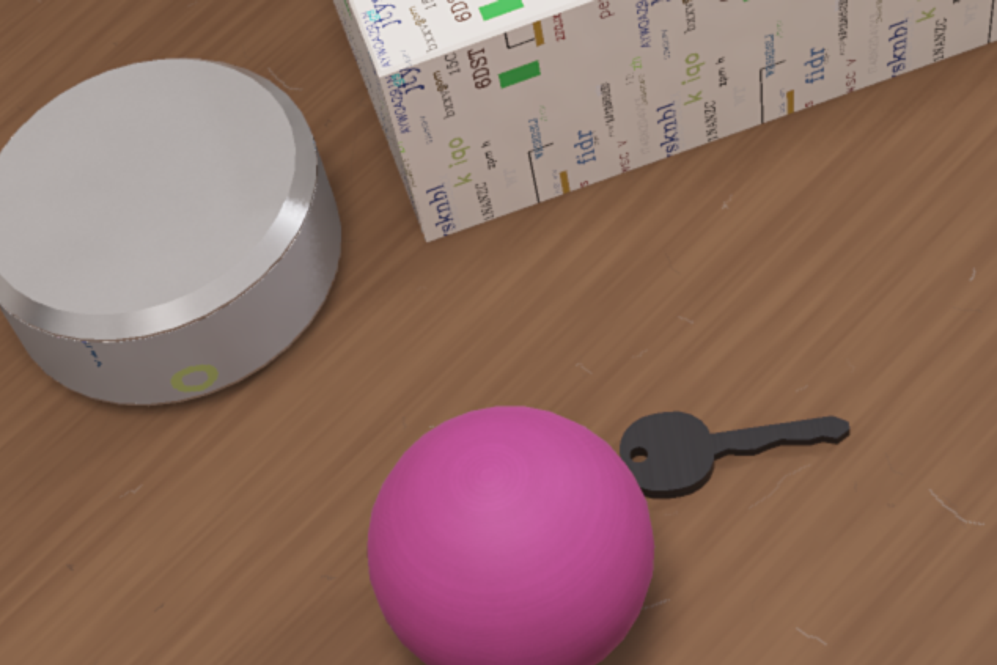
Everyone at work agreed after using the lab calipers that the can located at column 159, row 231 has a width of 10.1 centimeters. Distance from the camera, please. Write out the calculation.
Physical span ≈ 10.1 cm, as given
Endpoints: (3, 310), (318, 153)
Apparent span = √((318 - 3)² + (310 - 153)²) = 352 px
Focal length ≈ 1820 px
Depth = focal length × physical span / apparent span = 1820 × 10.1 / 352 = 52.2 cm
